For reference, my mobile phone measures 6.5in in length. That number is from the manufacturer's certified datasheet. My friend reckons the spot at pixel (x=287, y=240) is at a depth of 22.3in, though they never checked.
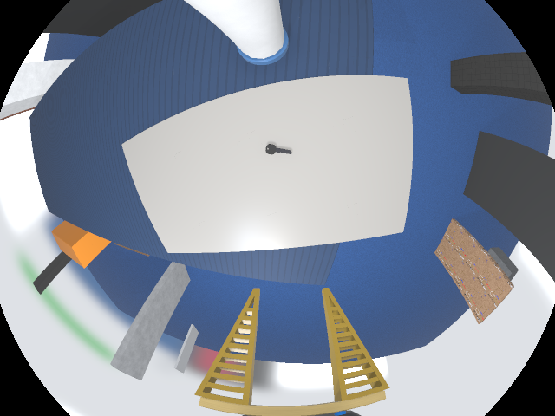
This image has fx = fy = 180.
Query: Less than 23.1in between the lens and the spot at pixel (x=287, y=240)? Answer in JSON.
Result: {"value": true}
